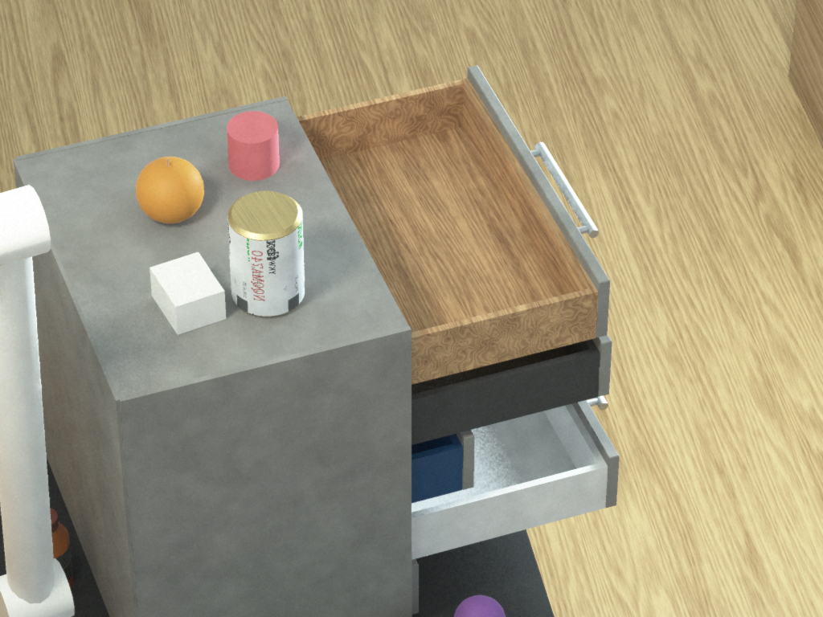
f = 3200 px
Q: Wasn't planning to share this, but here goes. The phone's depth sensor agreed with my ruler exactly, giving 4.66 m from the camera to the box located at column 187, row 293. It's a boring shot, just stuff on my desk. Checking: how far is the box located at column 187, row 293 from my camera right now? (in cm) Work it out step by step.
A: Depth ≈ 466.0 cm (as stated)
There's nothing to calculate: the depth is 466.0 cm.
